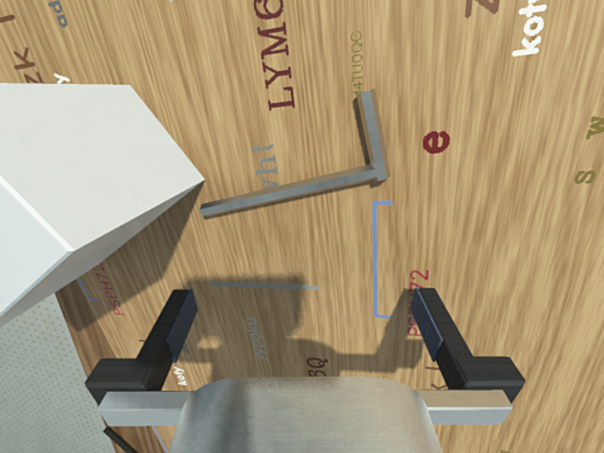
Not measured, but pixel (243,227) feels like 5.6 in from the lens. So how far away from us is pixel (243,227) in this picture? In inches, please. 5.5
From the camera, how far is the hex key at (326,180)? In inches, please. 4.6
